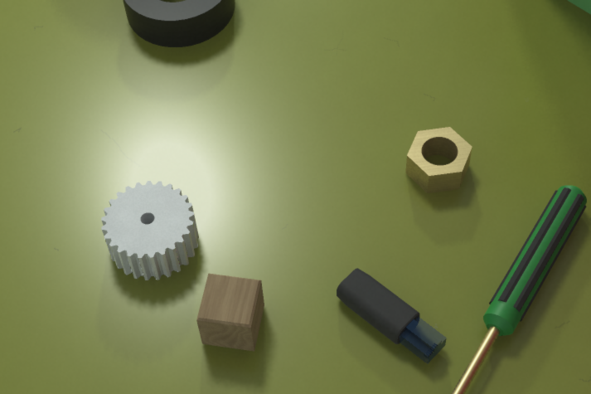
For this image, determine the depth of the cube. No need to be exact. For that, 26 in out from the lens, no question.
26 in

